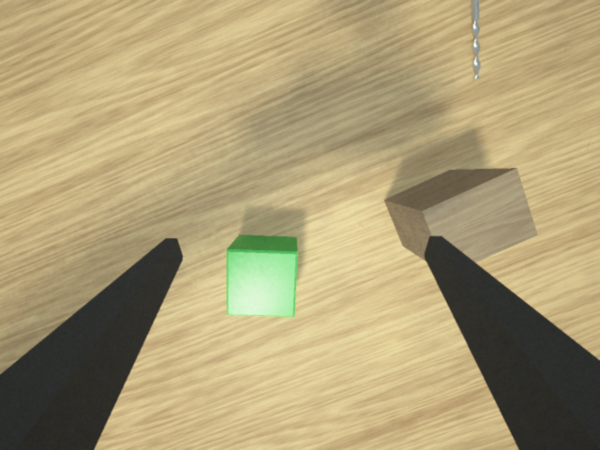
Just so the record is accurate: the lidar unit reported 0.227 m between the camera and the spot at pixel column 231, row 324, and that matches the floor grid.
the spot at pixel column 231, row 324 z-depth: 0.227 m
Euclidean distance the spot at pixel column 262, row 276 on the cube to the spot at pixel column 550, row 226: 0.23 m
